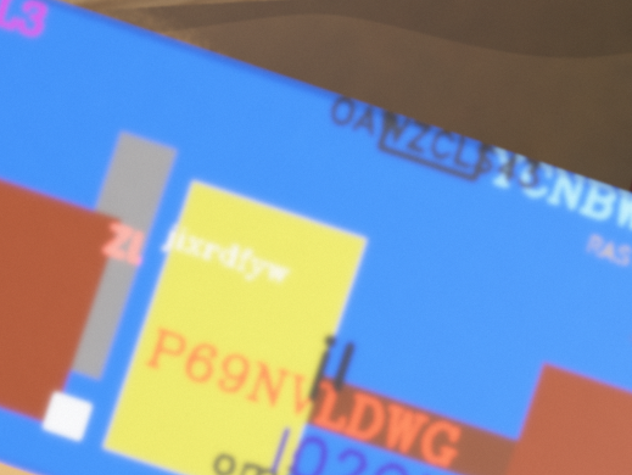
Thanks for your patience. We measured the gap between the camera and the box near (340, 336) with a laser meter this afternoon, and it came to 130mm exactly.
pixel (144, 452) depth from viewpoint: 128mm
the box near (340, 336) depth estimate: 130mm
